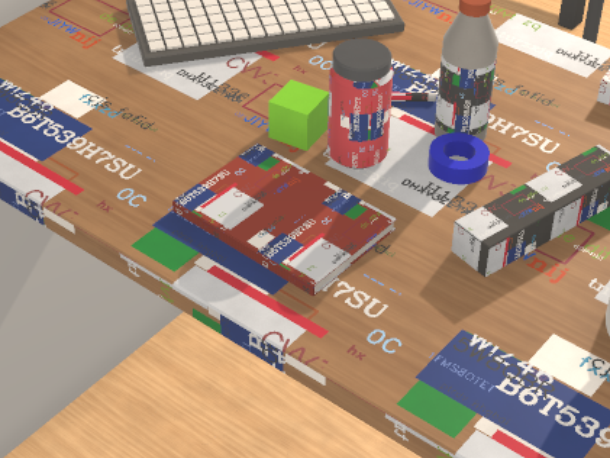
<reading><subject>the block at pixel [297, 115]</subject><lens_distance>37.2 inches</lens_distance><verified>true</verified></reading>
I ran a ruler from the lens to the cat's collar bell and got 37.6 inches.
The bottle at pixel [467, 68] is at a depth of 36.2 inches.
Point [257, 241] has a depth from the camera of 34.3 inches.
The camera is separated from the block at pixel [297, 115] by 37.2 inches.
